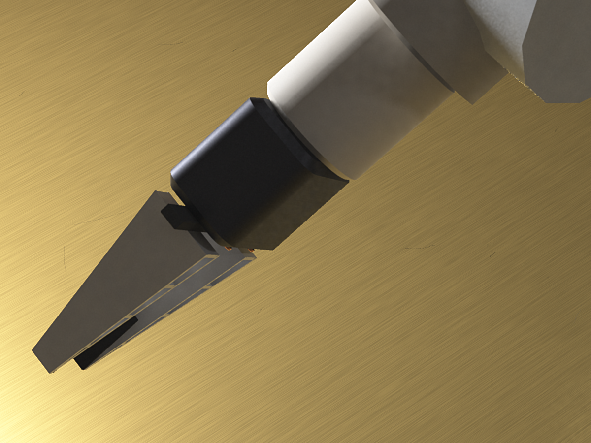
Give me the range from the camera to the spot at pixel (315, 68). The spot at pixel (315, 68) sits about 80.8 cm away.
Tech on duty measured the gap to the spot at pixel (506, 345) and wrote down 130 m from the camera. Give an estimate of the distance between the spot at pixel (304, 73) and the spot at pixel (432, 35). It comes to 6.5 cm.
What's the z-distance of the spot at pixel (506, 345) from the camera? It looks closer to 132.2 cm, so I'd double-check that 130 m.
